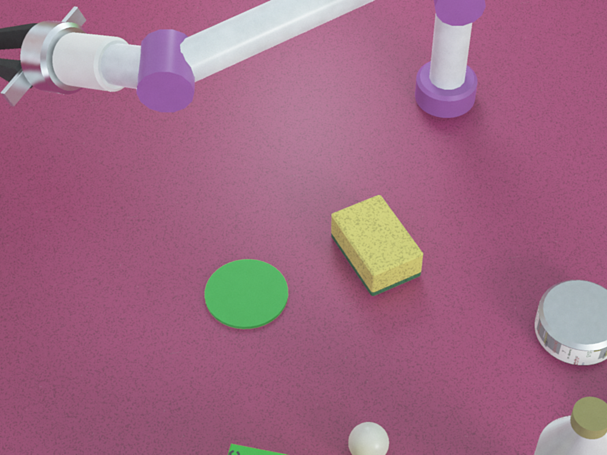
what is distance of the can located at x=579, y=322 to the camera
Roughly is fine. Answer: 116 centimetres
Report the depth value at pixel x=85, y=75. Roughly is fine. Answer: 118 centimetres
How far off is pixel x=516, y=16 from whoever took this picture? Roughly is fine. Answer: 150 centimetres
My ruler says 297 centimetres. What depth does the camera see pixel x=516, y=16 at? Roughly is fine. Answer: 297 centimetres
